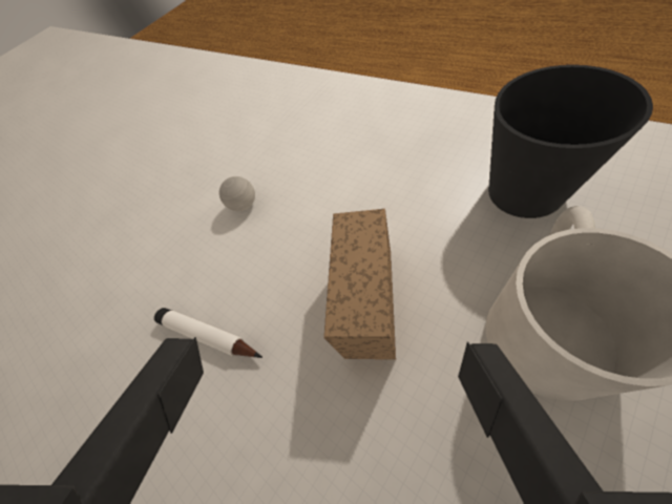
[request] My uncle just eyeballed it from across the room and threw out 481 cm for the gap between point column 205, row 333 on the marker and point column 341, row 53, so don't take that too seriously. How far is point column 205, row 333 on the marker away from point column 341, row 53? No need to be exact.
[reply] about 239 cm
